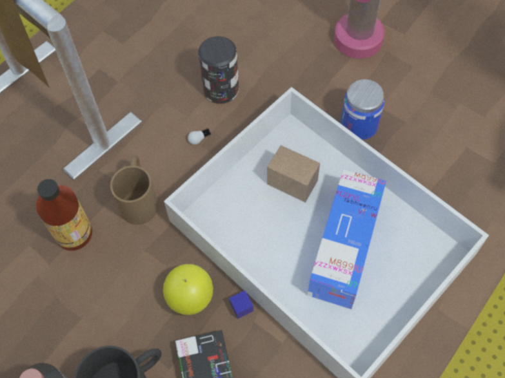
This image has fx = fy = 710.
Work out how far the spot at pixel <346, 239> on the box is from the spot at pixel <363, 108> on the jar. roughly 22.5 centimeters
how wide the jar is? roughly 6.4 centimeters
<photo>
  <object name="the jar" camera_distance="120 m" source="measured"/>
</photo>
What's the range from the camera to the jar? That 120 m doesn't fit this picture. I'd estimate 117.4 centimeters.
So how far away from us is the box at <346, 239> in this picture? roughly 108.4 centimeters
